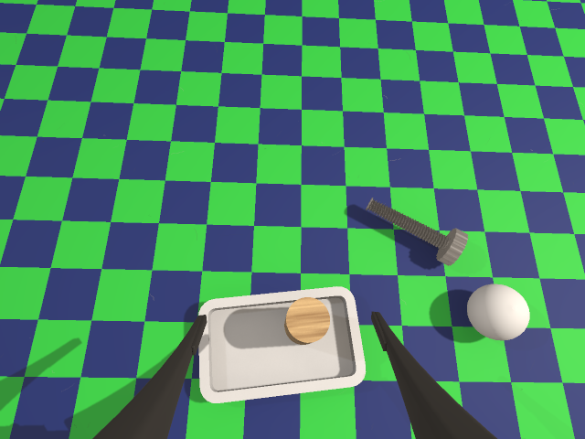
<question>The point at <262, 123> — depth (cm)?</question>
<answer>34 centimeters</answer>
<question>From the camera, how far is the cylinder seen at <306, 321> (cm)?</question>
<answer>23 centimeters</answer>
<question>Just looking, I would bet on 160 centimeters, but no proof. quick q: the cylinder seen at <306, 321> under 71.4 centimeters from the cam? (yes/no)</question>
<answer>Yes</answer>
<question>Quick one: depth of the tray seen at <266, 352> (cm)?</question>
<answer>26.9 centimeters</answer>
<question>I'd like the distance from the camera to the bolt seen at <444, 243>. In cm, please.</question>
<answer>28.8 centimeters</answer>
